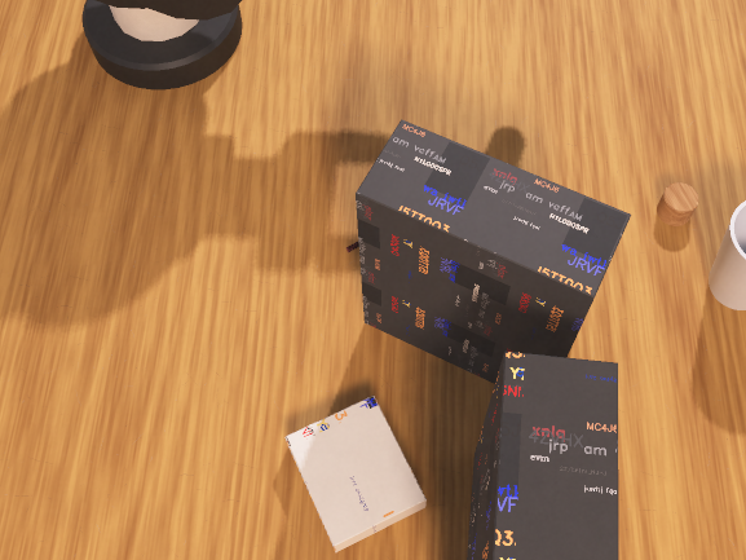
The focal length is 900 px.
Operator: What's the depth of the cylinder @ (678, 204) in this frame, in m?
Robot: Somewhere near 0.744 m.
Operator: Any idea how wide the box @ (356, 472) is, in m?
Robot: Roughly 0.07 m.
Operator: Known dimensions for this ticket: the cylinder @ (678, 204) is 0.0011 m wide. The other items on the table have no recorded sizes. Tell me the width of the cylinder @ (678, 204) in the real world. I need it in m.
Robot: It looks closer to 0.027 m, so I'd double-check that 0.0011 m.
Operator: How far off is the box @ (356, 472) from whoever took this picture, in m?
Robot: That's 0.636 m.
